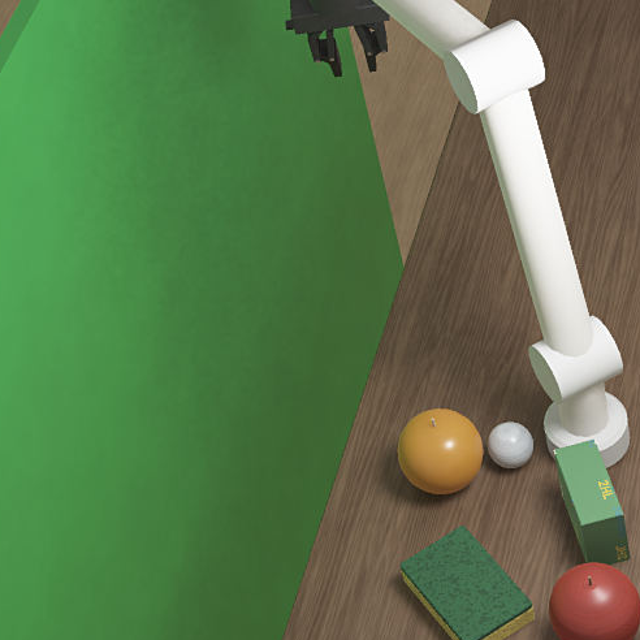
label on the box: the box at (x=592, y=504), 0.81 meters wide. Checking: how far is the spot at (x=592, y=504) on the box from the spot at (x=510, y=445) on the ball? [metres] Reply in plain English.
Just about 0.12 meters.
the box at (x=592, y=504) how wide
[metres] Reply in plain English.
It looks closer to 0.04 meters, so I'd double-check that 0.81 meters.
